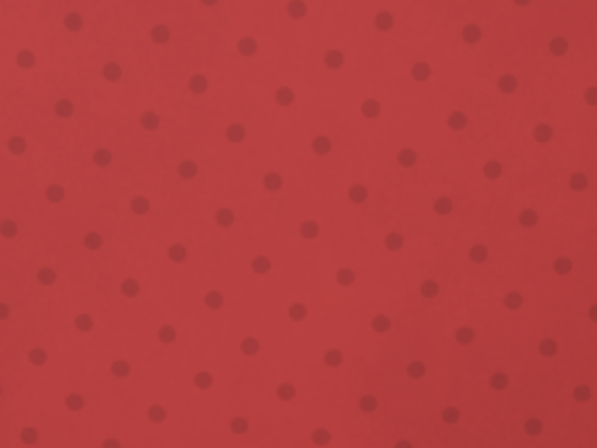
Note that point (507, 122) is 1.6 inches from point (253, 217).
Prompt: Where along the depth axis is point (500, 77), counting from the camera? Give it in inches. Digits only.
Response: 7

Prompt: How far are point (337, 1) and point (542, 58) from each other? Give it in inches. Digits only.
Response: 1.2

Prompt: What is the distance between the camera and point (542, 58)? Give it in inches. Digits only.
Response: 7

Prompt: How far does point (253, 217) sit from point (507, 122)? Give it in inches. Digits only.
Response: 1.6

